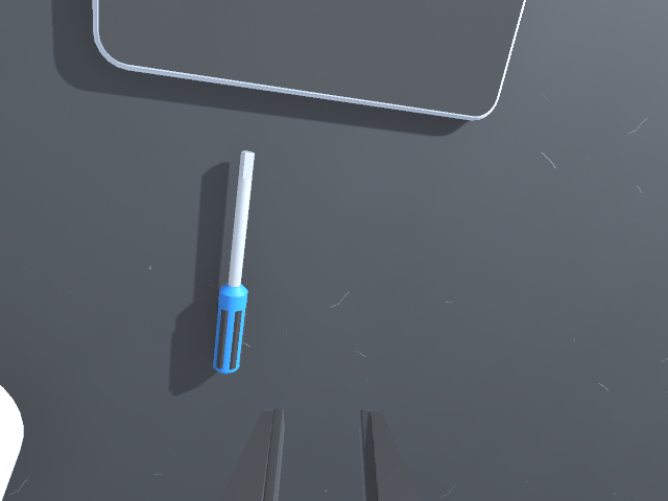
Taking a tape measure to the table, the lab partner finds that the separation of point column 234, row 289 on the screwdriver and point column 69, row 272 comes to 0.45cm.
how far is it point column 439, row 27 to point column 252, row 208 10.4cm
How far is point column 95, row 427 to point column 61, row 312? 6.3cm
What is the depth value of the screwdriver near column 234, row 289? 21.2cm
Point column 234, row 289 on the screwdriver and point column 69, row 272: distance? I think there's been a mix-up: it looks like 6.6cm, not 0.45cm.
